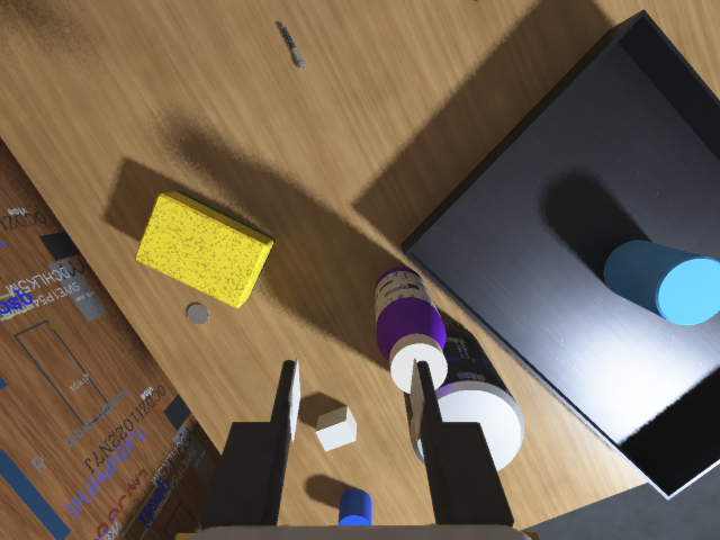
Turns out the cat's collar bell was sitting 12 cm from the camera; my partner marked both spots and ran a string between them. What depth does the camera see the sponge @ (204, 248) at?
~31 cm
